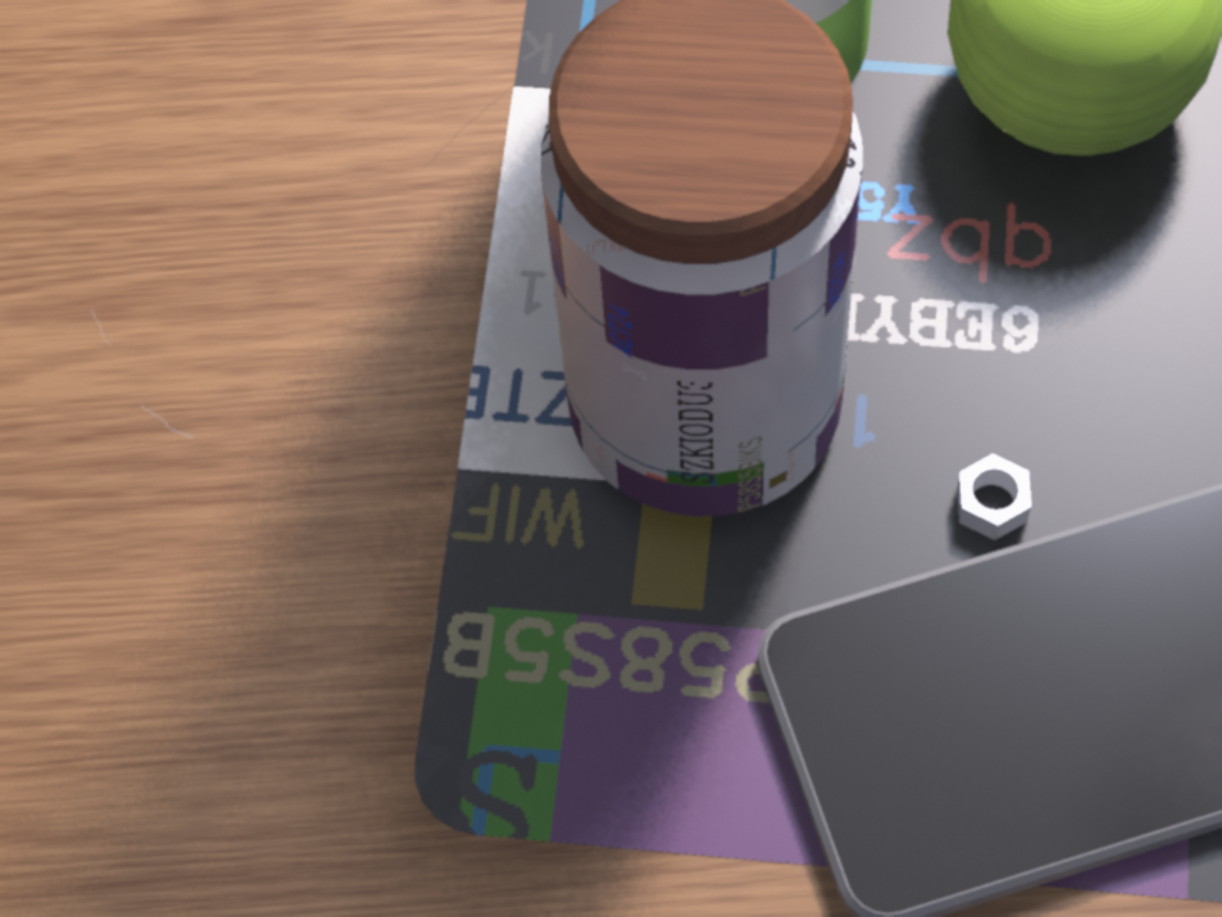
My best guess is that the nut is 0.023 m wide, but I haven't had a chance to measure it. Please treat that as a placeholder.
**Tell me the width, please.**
around 0.017 m

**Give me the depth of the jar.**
around 0.519 m

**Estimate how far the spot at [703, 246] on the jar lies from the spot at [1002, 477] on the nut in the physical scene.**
around 0.138 m

